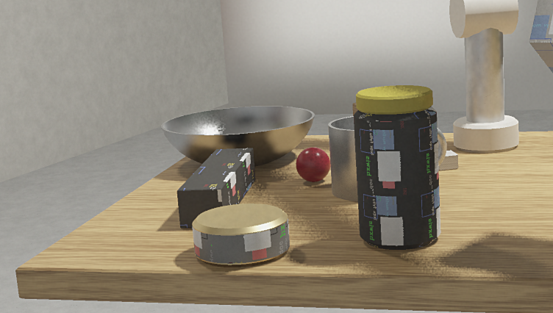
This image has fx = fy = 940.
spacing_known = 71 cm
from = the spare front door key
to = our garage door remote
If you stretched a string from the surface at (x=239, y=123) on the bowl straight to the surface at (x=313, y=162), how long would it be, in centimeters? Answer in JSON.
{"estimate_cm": 25.8}

